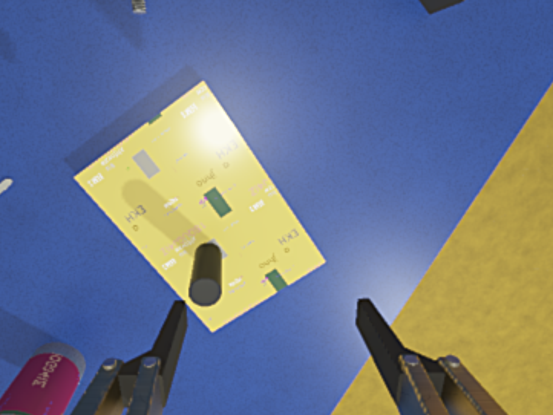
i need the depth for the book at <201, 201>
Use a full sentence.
Along the camera's viewing axis, the book at <201, 201> is 11 in out.
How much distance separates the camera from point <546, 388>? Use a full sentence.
Measured from the camera, point <546, 388> is 64.6 in away.
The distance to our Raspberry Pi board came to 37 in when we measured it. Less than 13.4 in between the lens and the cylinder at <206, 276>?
yes
